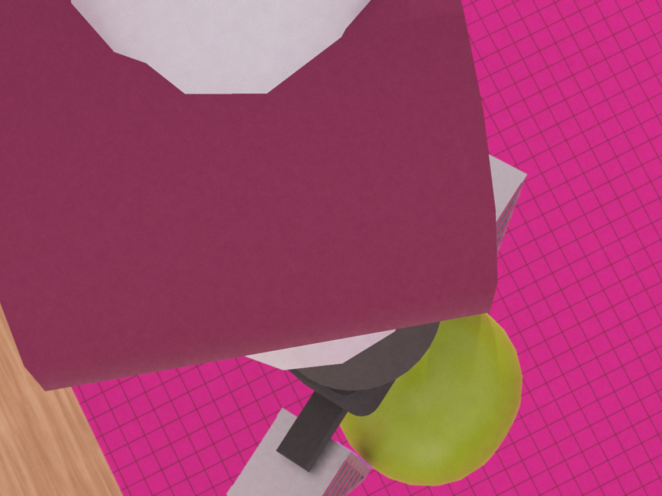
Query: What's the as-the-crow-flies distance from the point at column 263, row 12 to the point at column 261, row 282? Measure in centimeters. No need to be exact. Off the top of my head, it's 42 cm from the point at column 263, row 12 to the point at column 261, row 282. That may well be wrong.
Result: Approx. 6 cm.
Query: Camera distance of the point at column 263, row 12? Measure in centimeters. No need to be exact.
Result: Approx. 28 cm.
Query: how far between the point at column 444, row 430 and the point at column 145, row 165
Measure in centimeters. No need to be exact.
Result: Approx. 27 cm.
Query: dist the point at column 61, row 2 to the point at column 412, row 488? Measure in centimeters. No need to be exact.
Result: Approx. 55 cm.
